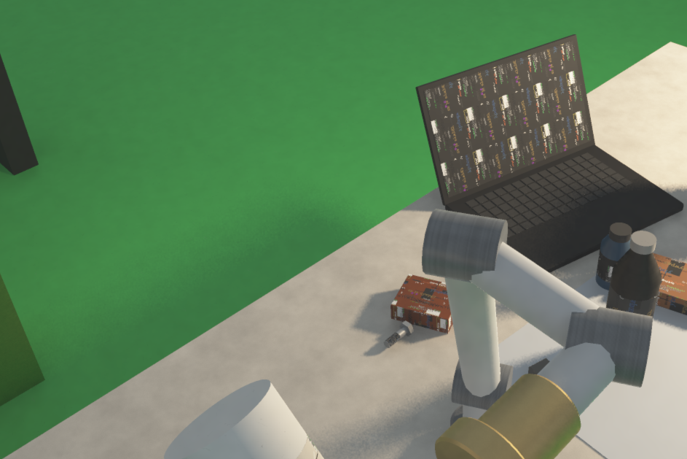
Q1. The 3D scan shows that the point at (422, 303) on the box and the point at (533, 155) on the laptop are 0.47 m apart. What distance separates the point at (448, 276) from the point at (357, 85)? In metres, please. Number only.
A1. 3.478

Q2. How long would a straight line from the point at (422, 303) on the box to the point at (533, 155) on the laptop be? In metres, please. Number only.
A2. 0.47

